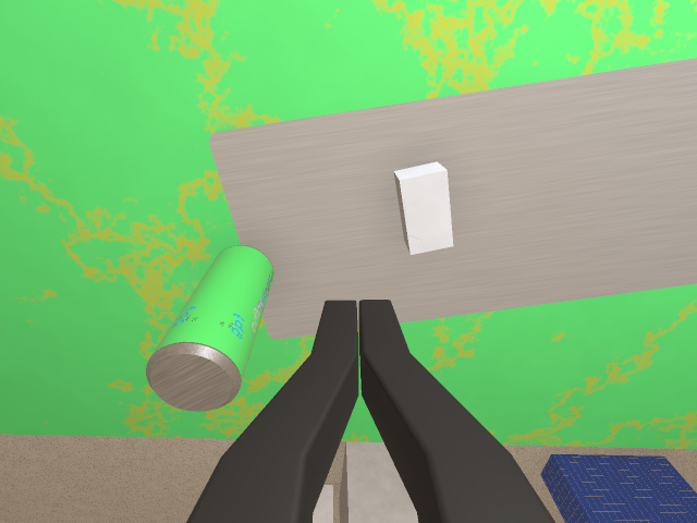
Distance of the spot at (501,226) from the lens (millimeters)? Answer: Approx. 308 millimetres
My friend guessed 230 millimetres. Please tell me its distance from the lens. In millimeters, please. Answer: Approx. 308 millimetres
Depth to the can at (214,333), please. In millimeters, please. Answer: Approx. 203 millimetres
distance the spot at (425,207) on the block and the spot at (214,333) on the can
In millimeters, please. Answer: Approx. 171 millimetres
